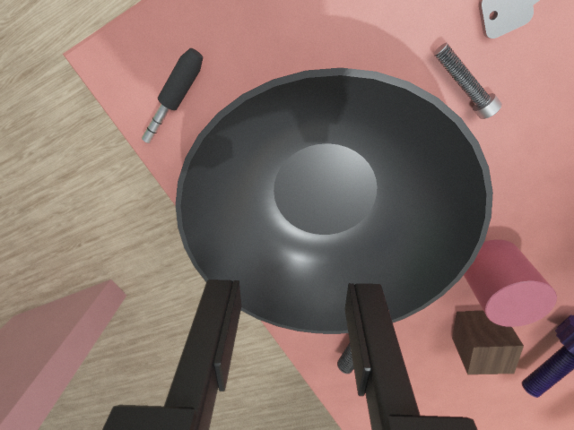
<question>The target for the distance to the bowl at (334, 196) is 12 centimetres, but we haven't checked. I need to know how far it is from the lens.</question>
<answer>Approximately 22.1 centimetres.</answer>
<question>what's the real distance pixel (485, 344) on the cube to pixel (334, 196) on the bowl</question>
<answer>Approximately 16.3 centimetres.</answer>
